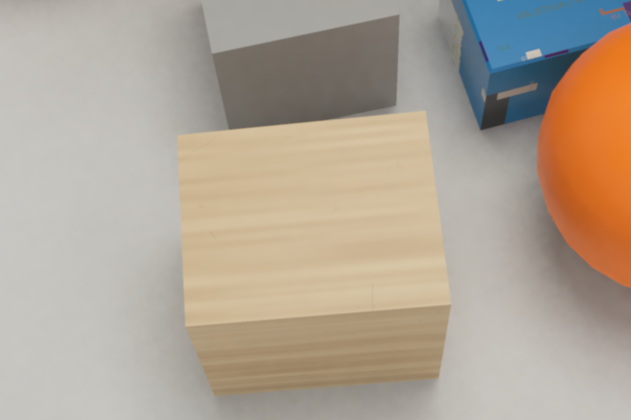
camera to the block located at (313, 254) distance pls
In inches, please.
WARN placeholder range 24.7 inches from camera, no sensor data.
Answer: 11.3 inches.
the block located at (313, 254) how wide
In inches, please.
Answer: 2.3 inches.
